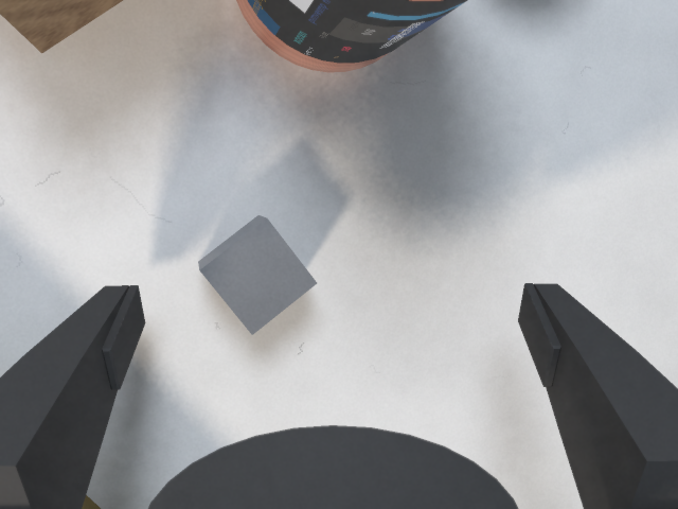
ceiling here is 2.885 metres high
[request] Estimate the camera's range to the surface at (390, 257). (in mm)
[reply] 201 millimeters
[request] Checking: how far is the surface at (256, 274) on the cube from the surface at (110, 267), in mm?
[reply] 43 millimeters
